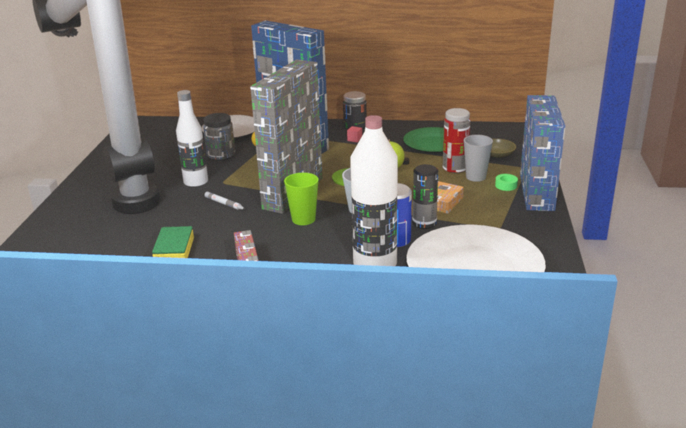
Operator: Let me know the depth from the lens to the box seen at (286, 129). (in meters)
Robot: Looks like 1.68 metres.
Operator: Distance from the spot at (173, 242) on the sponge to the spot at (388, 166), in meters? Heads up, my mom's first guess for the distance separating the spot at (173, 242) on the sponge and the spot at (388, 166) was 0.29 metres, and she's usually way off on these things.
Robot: Straight line: 0.49 metres.
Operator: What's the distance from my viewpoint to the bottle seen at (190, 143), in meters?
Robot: About 1.82 metres.
